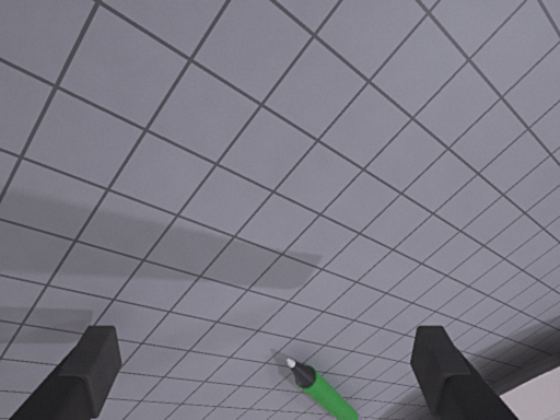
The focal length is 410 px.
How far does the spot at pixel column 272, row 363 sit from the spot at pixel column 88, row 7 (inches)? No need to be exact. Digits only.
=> 6
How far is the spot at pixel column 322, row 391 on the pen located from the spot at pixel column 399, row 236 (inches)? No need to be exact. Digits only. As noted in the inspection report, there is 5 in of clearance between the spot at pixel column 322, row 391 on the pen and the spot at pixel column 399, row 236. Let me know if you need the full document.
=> 5
